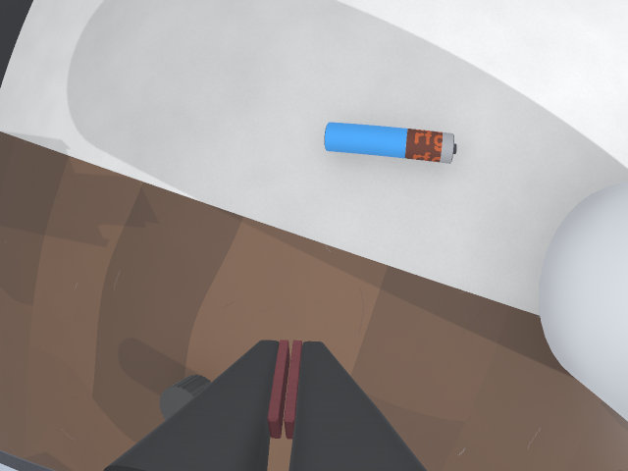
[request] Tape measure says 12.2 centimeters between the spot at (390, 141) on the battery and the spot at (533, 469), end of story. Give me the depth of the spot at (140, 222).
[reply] approx. 14.2 centimeters
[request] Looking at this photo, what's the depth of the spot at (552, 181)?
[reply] approx. 10.9 centimeters
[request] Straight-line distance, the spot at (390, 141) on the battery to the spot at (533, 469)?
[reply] 12.2 centimeters
